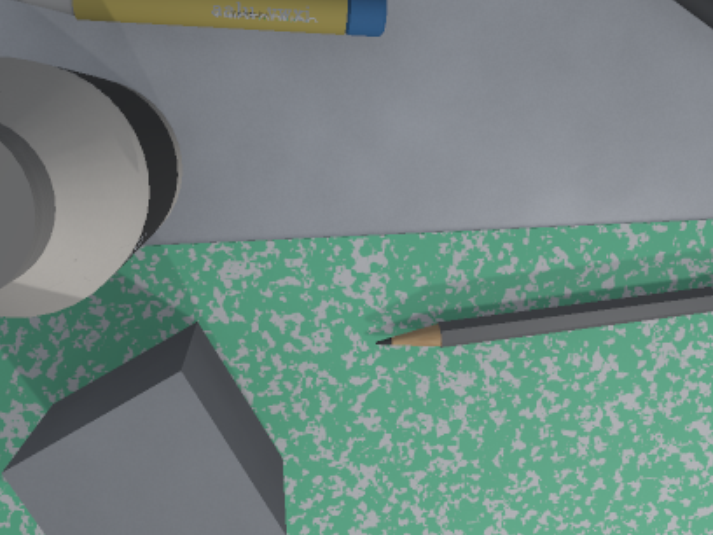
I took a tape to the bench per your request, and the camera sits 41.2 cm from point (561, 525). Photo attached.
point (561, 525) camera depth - 41.2 cm
